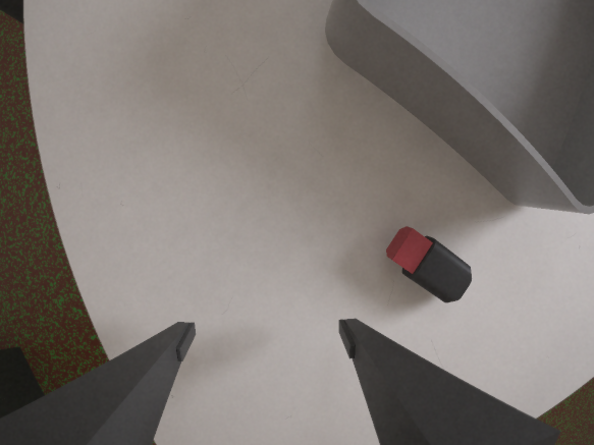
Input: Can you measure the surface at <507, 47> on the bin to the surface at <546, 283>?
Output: 150 millimeters
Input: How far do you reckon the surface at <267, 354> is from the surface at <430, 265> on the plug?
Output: 95 millimeters
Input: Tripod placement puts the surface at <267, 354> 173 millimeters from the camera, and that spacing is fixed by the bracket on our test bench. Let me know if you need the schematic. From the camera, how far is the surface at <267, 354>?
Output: 173 millimeters
